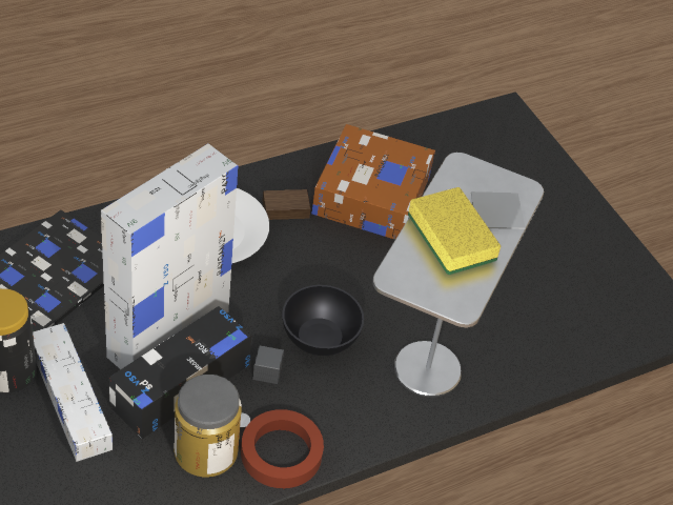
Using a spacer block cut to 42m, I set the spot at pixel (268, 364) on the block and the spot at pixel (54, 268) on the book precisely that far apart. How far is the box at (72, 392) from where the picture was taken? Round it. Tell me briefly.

Around 1.8m.

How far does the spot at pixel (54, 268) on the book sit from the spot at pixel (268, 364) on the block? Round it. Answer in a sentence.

About 0.4m, going by the photo. Is 42m a typo?

